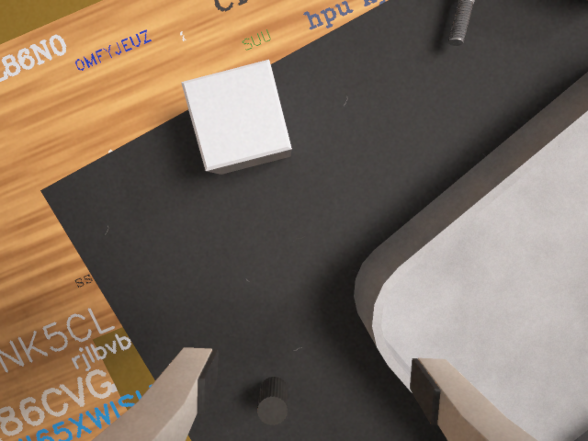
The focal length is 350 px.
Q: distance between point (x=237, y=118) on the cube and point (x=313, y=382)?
15.7 cm.

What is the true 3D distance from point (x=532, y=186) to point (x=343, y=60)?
12.8 cm.

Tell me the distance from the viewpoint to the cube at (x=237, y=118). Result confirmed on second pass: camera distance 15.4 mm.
I think there's been a mix-up: it looks like 15.4 cm, not 15.4 mm.

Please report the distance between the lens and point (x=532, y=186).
19.7 cm.

